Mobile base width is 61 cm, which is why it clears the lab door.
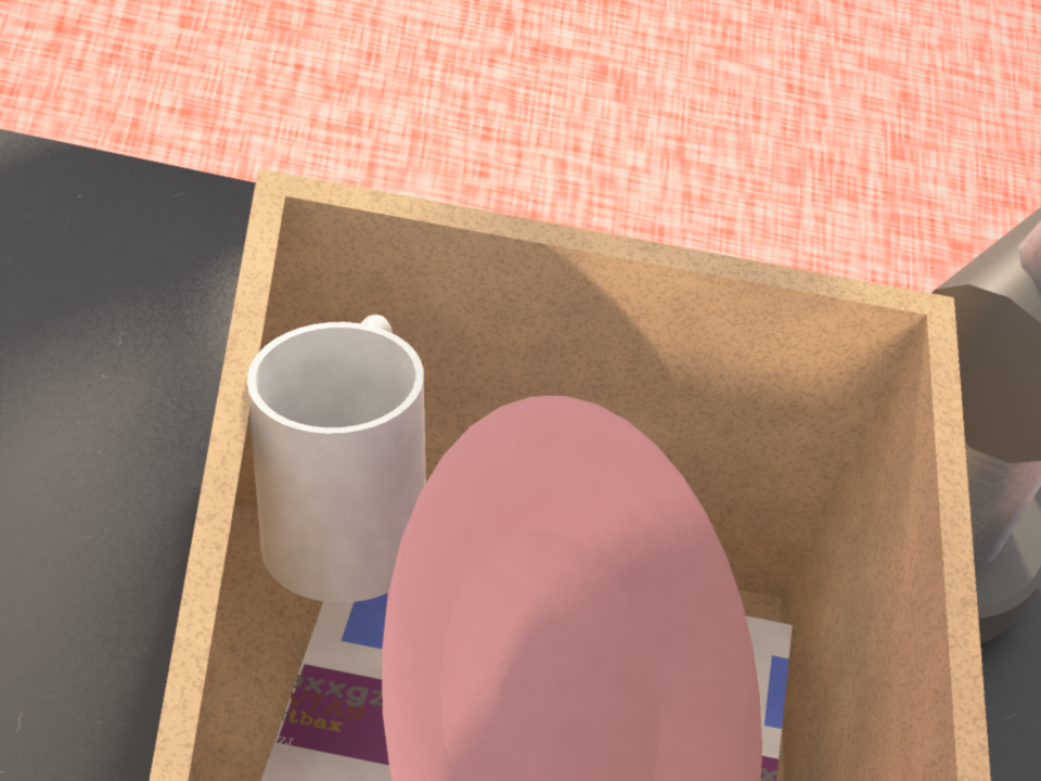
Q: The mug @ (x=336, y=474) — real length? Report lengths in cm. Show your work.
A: Distance from the camera ≈ 95.4 cm
Edge pixels: (330, 323), (353, 601)
Apparent size = √((353 - 330)² + (601 - 323)²) = 279 px
Focal length ≈ 2420 px
Real size = distance from the camera · apparent size / focal length = 95.4 · 279 / 2420 = 11.0 cm
